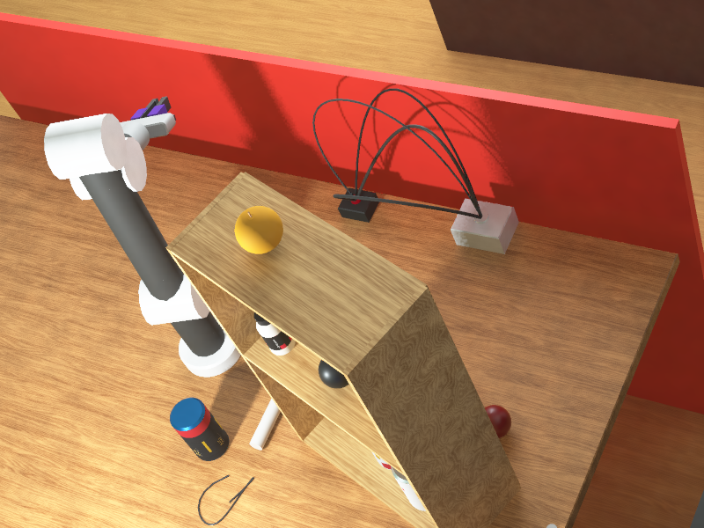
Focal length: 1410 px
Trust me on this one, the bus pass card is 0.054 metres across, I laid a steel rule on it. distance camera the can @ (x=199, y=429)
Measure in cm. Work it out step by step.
Real span ≈ 6.3 cm
Edge pixels: (185, 440), (214, 417)
Apparent span = √((214 - 185)² + (440 - 417)²) = 37 px
Depth = focal length × real span / apparent span = 1410 × 6.3 / 37 = 240.1 cm
